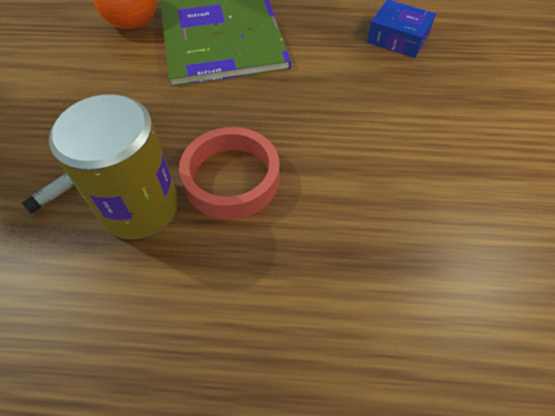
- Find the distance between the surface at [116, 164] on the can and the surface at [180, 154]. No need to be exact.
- roughly 14 centimeters
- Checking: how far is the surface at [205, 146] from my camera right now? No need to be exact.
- Somewhere near 42 centimeters.
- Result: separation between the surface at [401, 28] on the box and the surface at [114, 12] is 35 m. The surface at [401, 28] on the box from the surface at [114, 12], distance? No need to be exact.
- It looks closer to 35 centimeters, so I'd double-check that 35 m.
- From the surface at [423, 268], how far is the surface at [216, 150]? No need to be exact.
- Roughly 23 centimeters.
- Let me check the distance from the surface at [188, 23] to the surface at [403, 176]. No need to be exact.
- They're about 34 centimeters apart.
